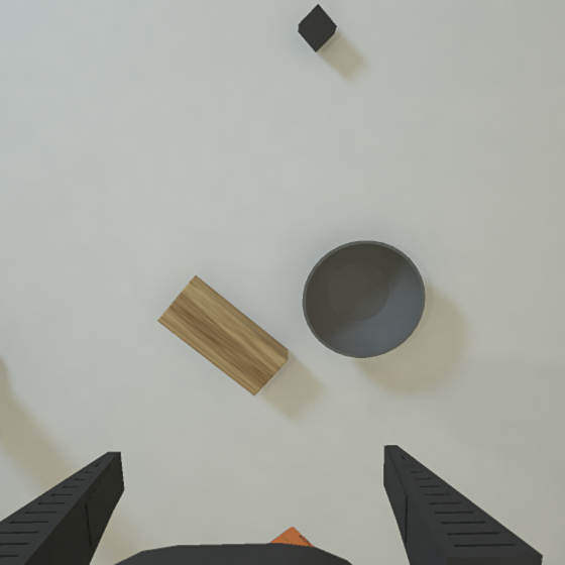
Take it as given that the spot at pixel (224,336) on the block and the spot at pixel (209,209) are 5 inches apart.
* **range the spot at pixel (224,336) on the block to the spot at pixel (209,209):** 5 inches.
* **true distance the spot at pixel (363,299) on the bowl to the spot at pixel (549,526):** 14.2 inches.
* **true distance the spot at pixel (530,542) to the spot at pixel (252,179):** 20.9 inches.
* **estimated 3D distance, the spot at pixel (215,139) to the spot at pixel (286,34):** 4.4 inches.
